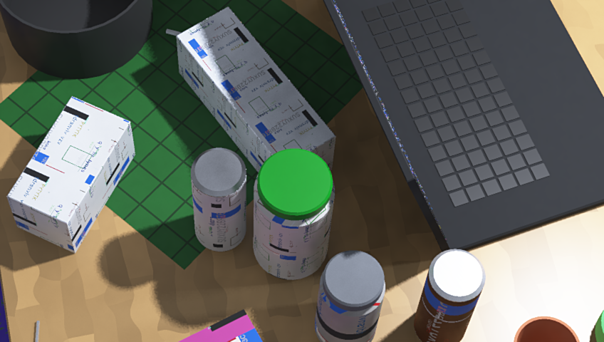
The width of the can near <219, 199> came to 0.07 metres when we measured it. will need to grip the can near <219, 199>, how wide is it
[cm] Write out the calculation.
Physical span = 7.0 cm, as given
Answer: 7.0 cm
